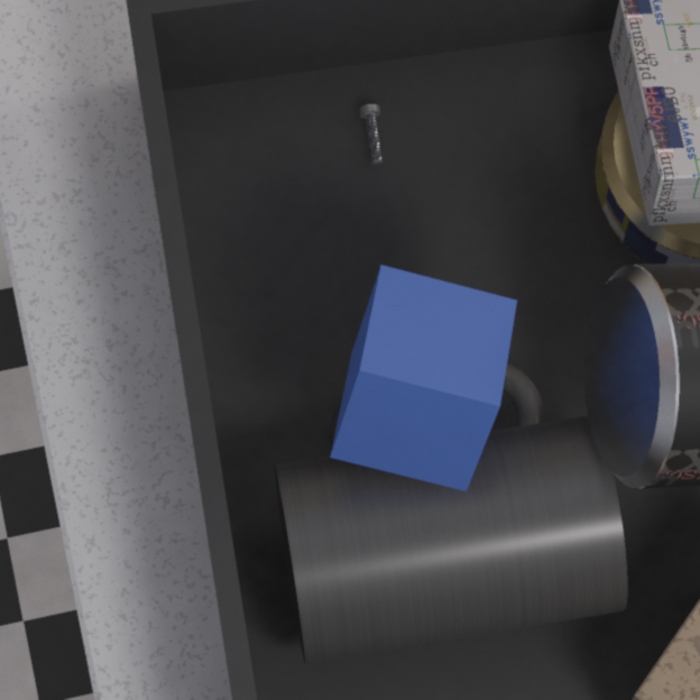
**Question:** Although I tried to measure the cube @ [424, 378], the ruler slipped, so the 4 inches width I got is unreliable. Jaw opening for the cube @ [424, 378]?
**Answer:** 2.1 inches

